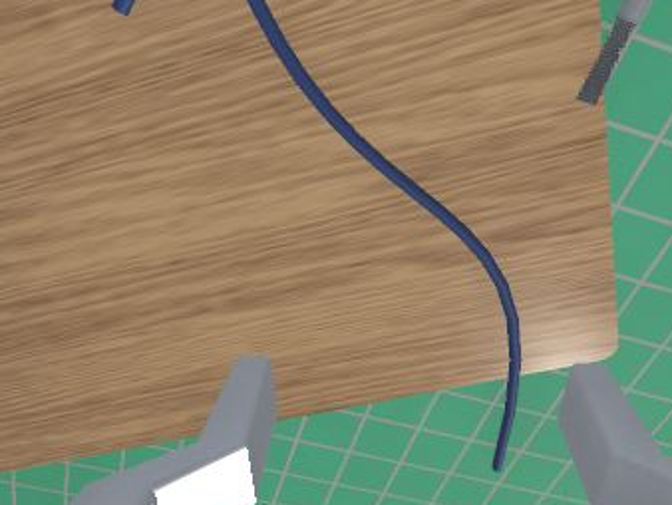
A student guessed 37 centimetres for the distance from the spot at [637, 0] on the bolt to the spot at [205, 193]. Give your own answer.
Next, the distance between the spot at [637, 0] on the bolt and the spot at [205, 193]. 17.2 centimetres
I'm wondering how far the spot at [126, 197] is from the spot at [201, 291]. 5.4 centimetres
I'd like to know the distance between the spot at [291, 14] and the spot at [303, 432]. 21.9 centimetres
